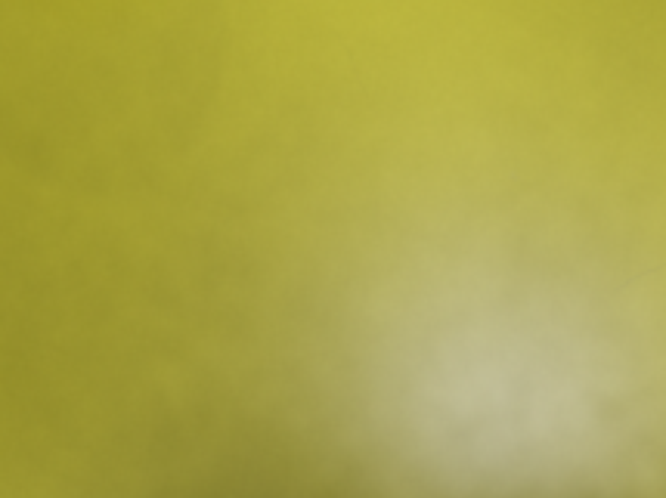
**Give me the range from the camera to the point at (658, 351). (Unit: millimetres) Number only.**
243

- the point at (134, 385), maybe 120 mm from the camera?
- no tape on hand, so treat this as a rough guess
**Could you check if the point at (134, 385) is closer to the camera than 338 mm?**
yes

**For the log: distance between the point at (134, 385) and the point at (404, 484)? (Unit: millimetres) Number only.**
59

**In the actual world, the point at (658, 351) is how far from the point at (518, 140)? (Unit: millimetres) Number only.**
50

